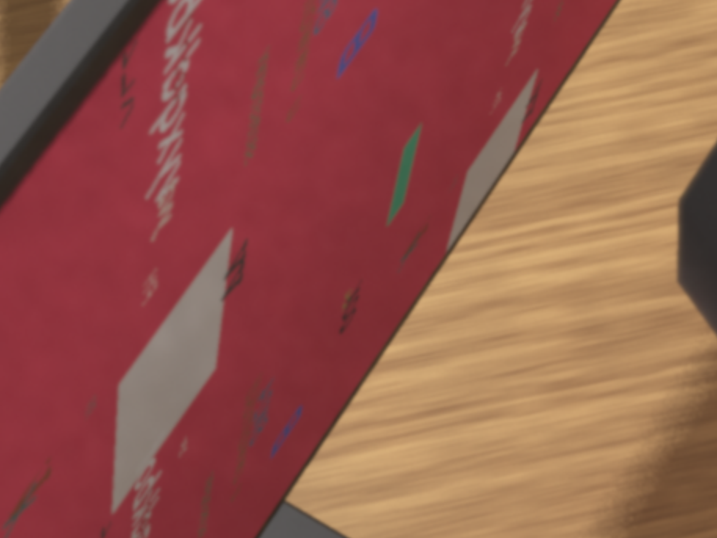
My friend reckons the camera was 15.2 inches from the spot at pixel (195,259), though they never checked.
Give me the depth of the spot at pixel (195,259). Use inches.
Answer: Approx. 19.7 inches.
